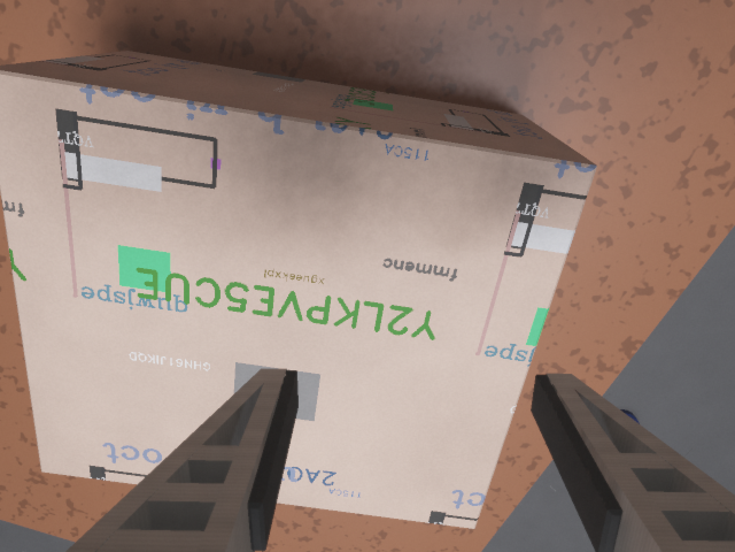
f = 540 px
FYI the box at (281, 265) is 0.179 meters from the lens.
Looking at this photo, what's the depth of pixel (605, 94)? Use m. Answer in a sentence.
It's 0.247 meters away.
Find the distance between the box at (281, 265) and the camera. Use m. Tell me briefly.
0.179 meters.
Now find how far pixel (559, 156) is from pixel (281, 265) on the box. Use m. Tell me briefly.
Straight line: 0.095 meters.
